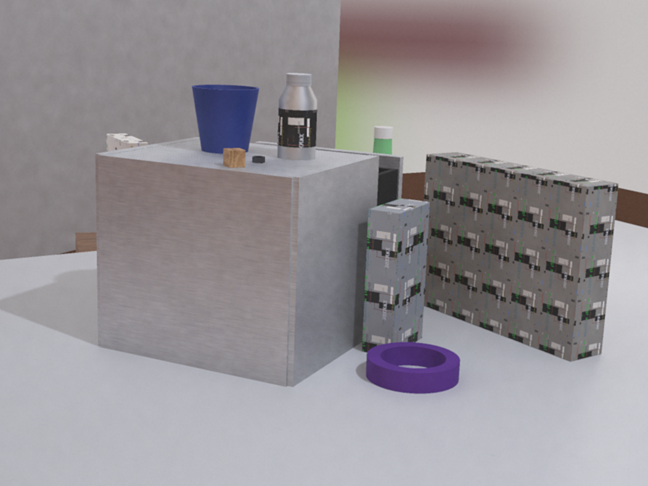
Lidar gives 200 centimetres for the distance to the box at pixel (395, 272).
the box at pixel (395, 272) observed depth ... 200 centimetres
